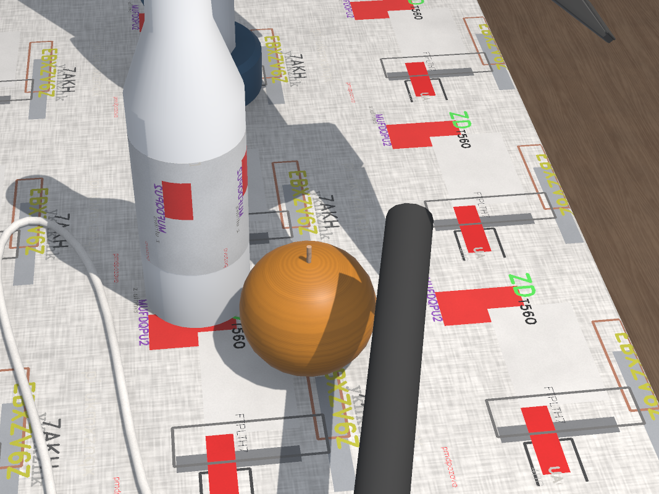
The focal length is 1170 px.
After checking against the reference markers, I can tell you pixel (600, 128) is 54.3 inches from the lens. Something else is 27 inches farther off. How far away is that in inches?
81.3 inches

